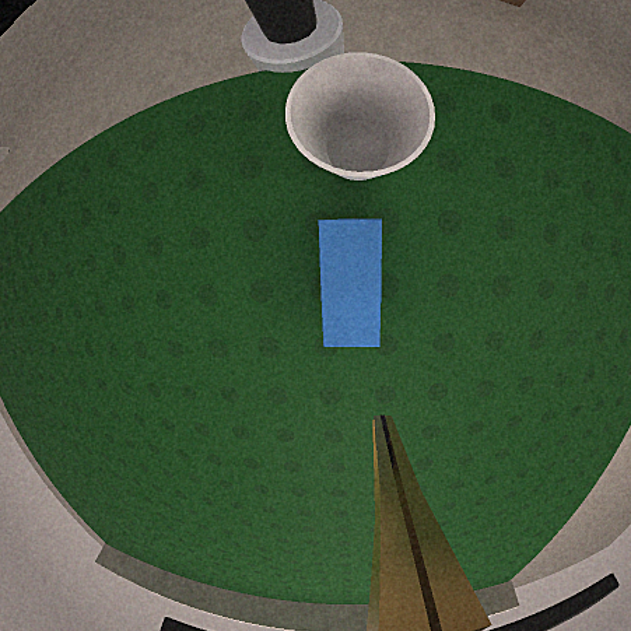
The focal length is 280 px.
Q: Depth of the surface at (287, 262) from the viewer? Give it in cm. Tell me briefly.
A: Looks like 24.5 cm.
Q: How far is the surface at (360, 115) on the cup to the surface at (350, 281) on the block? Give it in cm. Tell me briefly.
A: Roughly 13.8 cm.
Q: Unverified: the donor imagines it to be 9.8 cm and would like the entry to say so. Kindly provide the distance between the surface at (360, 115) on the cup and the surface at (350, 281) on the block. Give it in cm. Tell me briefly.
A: Just about 13.8 cm.
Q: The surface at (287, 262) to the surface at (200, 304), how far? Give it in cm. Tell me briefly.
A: About 9.9 cm.
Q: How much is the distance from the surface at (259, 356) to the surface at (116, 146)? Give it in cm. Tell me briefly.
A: roughly 29 cm
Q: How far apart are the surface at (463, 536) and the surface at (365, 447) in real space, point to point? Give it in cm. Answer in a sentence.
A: The distance is about 33.7 cm.
